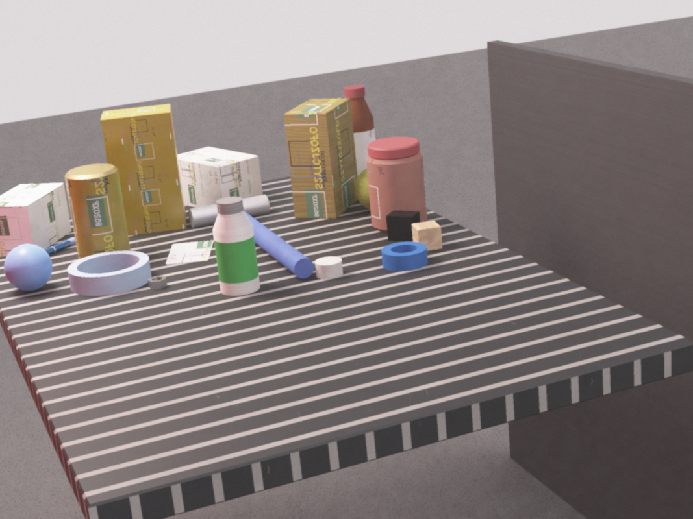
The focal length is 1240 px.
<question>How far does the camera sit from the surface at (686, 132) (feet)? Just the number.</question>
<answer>5.2</answer>
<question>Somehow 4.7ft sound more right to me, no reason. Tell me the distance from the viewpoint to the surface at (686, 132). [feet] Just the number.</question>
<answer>5.2</answer>
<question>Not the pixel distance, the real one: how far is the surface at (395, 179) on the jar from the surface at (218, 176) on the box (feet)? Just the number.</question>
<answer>1</answer>
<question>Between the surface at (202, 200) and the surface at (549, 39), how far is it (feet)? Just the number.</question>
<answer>17.9</answer>
